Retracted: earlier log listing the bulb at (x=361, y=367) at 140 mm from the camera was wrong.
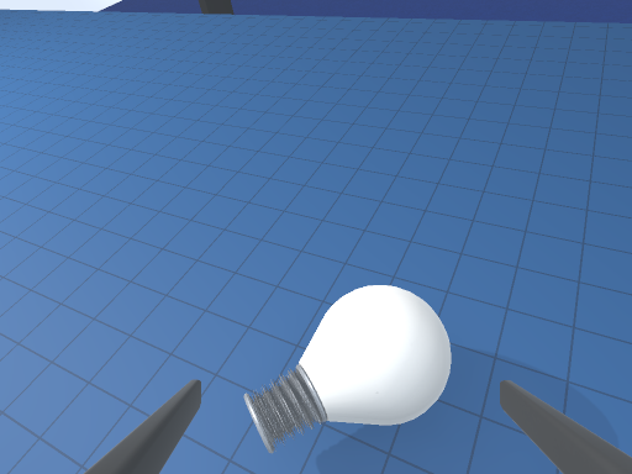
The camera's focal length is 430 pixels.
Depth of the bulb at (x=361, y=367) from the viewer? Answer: 161 mm
